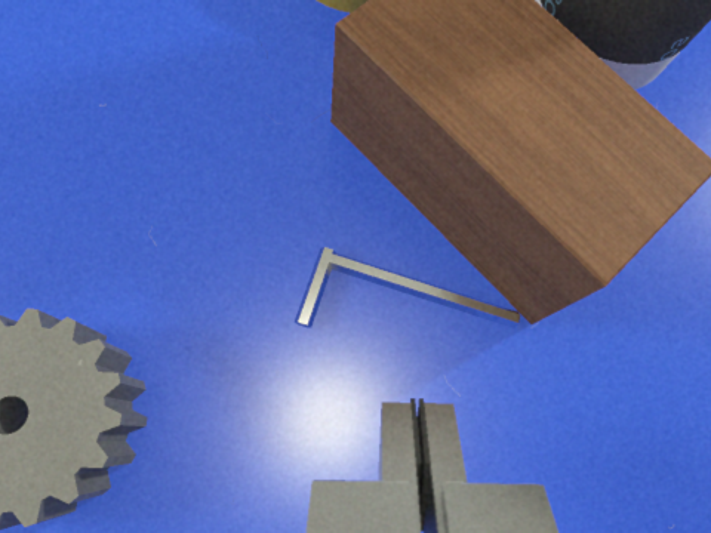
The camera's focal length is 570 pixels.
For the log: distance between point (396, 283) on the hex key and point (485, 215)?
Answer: Approximately 1.2 inches.
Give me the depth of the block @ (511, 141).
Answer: Approximately 4.8 inches.
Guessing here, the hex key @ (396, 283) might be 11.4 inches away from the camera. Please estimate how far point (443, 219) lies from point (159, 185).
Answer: Approximately 3.1 inches.
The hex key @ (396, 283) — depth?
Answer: Approximately 5.9 inches.
